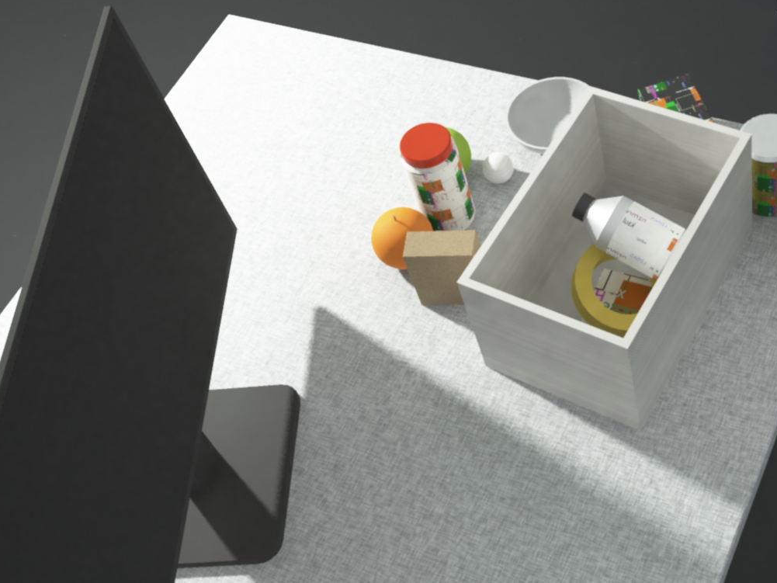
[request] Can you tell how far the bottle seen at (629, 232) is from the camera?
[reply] 1.32 m.
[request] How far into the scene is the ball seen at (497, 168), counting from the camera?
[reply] 1.55 m.
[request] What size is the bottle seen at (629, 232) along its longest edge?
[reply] 0.12 m.
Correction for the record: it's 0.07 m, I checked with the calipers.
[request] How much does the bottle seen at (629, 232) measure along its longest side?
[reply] 0.07 m.
